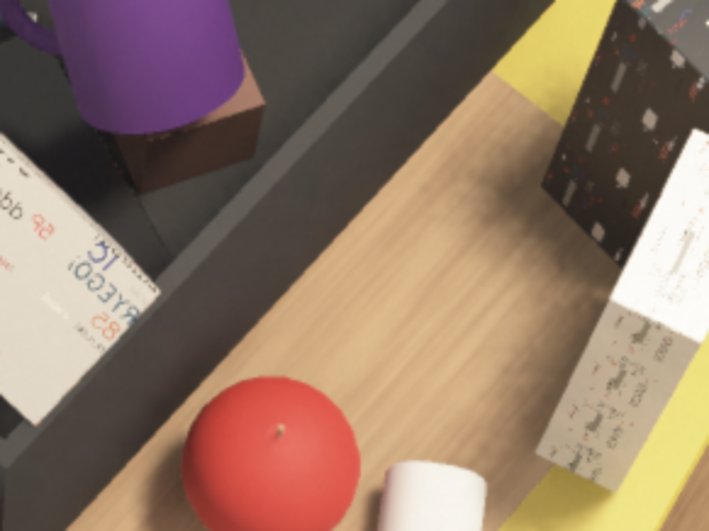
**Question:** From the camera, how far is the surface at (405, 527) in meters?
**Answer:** ~1.42 m

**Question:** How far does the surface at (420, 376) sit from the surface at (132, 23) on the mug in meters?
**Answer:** ~0.22 m

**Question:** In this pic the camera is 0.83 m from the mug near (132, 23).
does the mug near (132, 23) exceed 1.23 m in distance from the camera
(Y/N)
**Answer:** N

